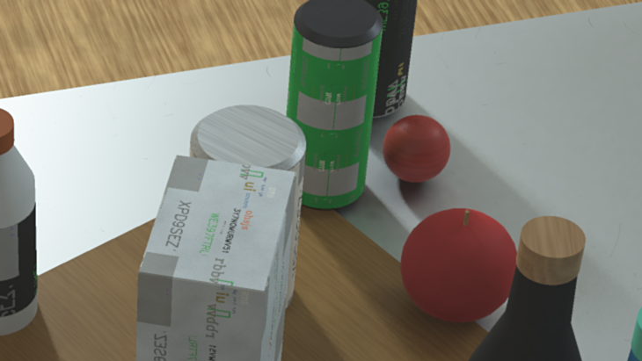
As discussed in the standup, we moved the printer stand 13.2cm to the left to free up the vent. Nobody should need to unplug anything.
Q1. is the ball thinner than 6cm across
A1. yes

